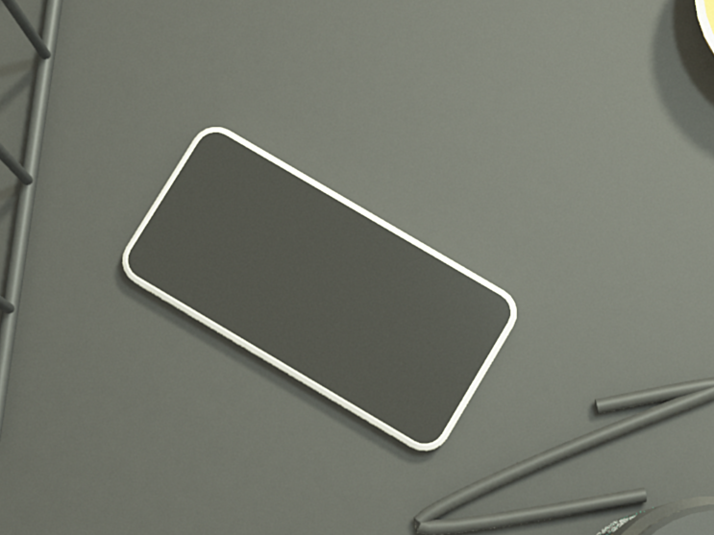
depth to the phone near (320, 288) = 71.3 centimetres
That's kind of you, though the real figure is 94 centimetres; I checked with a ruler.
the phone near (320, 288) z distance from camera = 94 centimetres
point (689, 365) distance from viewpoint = 93.9 centimetres
